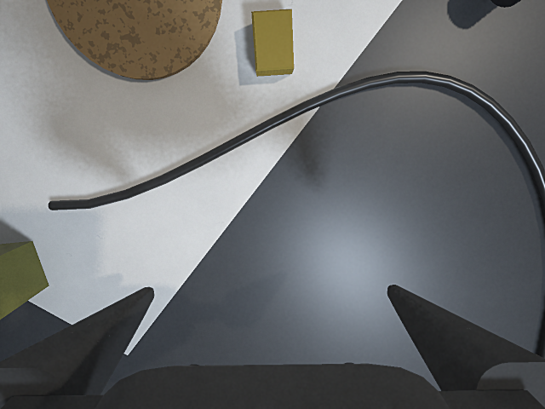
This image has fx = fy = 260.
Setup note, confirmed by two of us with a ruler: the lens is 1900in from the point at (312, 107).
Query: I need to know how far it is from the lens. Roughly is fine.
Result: Roughly 6in. The 1900in figure must have the wrong number or unit.
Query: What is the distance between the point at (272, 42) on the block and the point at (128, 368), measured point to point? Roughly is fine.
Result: 10in
